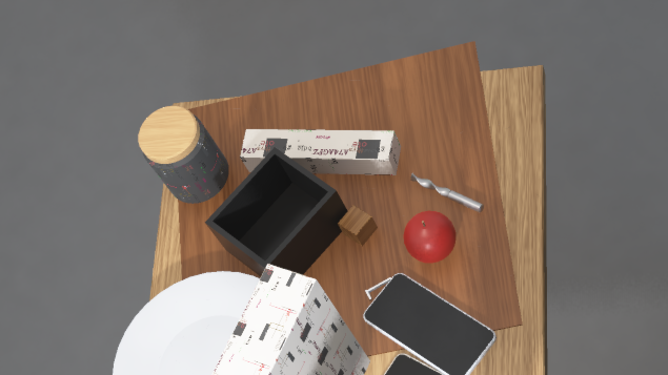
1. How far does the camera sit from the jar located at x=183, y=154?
approx. 1.72 meters
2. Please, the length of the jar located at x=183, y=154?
approx. 0.13 meters
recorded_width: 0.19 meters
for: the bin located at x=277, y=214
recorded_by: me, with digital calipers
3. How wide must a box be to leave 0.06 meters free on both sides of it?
0.31 meters
